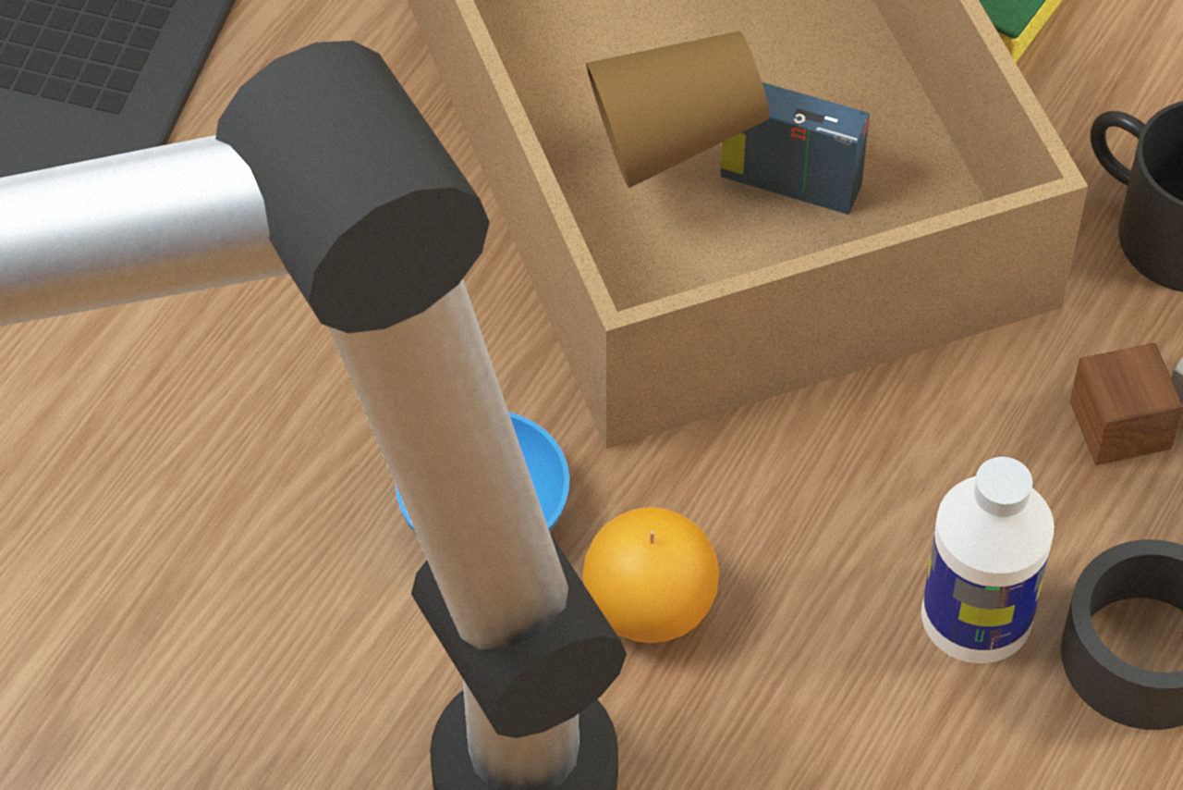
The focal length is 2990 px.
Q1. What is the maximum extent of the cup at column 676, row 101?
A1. 10 cm

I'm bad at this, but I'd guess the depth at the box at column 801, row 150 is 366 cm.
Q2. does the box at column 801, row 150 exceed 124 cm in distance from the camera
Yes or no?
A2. Yes

